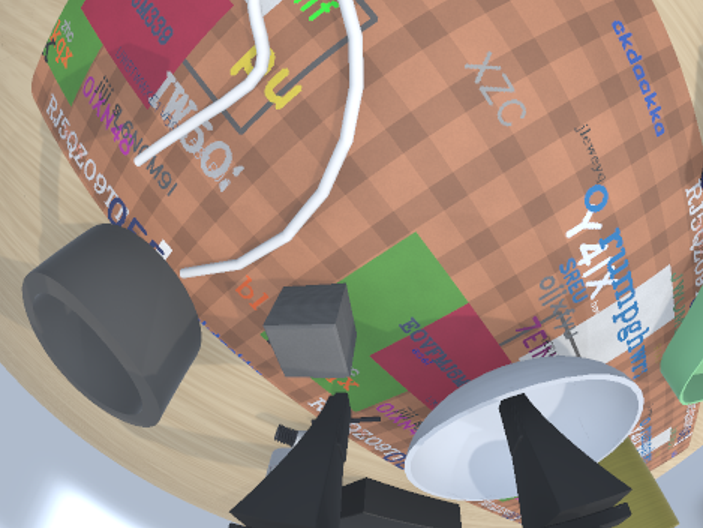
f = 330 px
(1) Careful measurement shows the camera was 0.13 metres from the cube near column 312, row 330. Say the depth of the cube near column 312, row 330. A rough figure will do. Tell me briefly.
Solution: The answer is 0.13 metres.
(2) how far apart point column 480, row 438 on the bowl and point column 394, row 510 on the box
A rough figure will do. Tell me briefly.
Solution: I get 0.13 metres.
